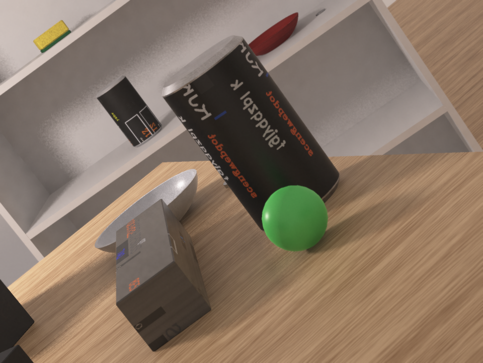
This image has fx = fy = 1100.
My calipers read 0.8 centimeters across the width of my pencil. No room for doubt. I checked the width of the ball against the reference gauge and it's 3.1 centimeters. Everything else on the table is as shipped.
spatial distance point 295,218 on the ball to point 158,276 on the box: 7.6 centimeters
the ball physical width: 3.1 centimeters
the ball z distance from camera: 51.1 centimeters
